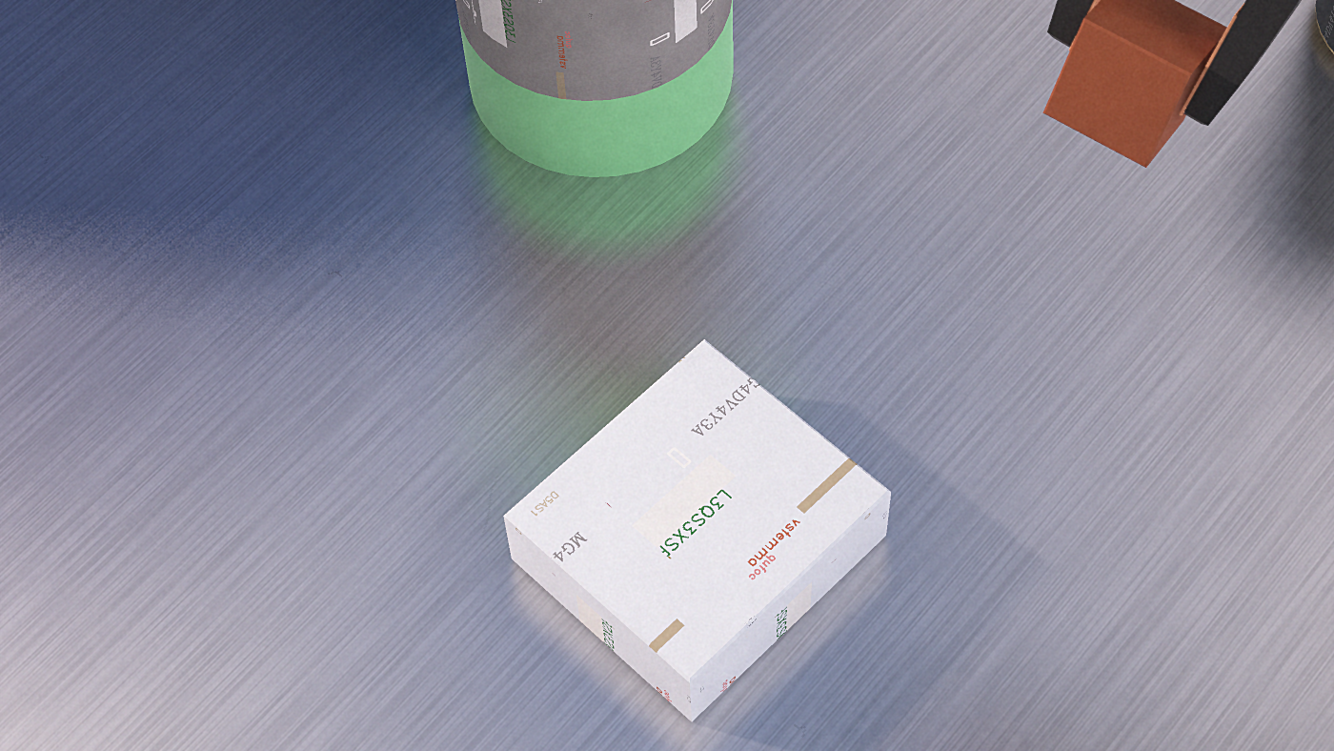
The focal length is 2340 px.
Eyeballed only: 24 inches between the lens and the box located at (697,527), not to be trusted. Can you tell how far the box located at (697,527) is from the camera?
Approx. 25.9 inches.
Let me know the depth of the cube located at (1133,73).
Approx. 19 inches.
